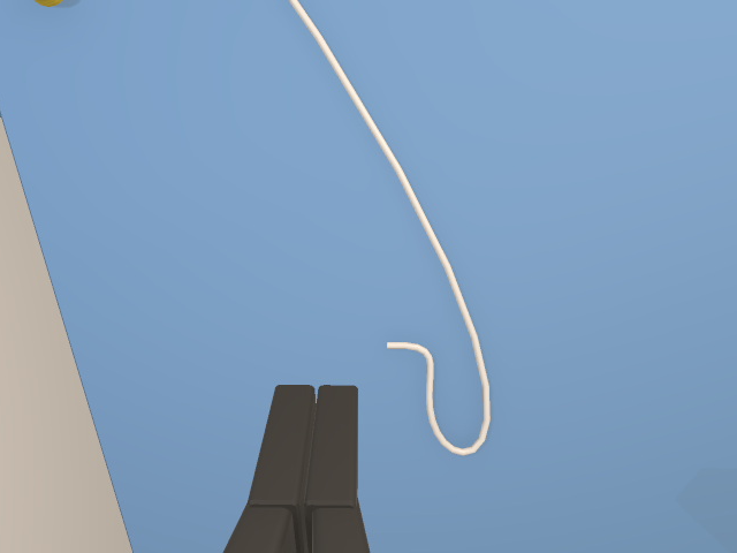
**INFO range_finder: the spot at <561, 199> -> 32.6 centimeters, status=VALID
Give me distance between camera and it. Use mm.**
326 mm

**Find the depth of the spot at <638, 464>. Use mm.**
347 mm

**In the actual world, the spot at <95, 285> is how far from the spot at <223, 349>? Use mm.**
99 mm

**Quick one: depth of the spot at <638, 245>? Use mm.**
333 mm

